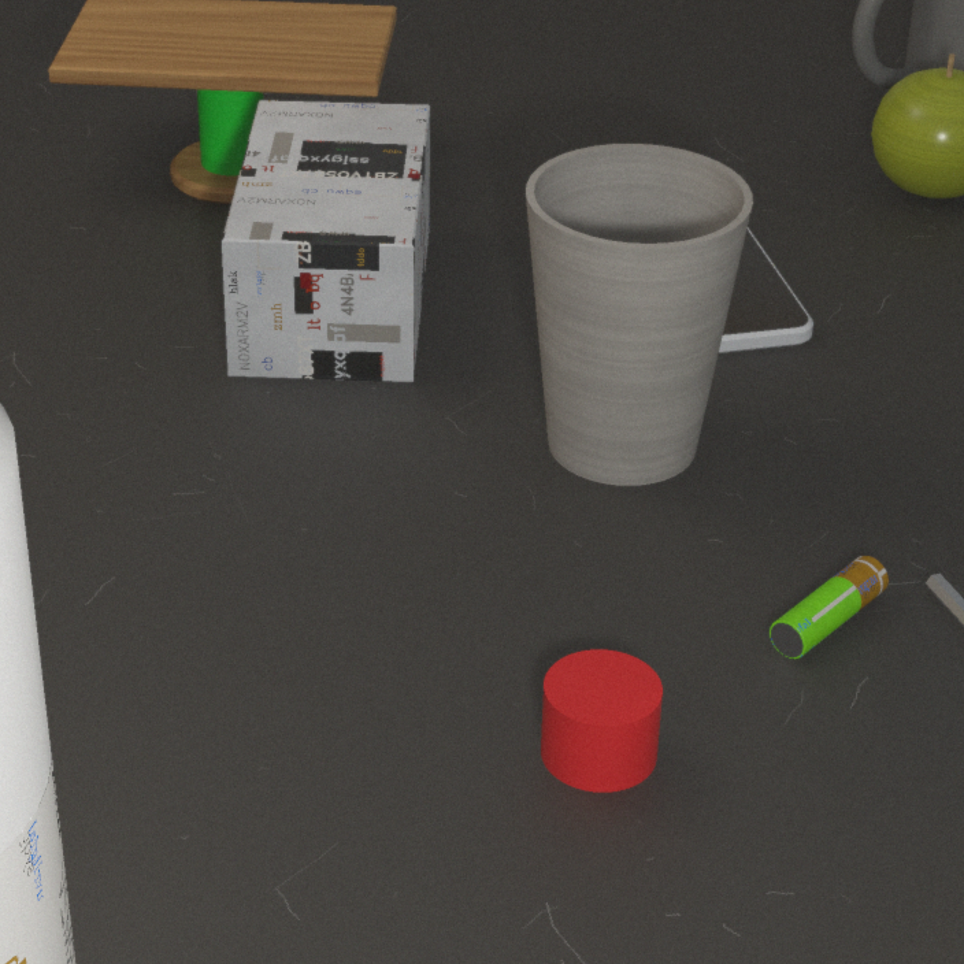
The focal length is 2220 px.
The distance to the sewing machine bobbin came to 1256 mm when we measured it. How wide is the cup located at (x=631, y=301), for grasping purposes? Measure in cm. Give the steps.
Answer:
Depth ≈ 79.1 cm
Edge pixels: (537, 322), (729, 305)
Size in the image = √((729 − 537)² + (322 − 305)²) = 193 px
Real size = depth × size in the image / focal length = 79.1 × 193 / 2220 = 6.9 cm
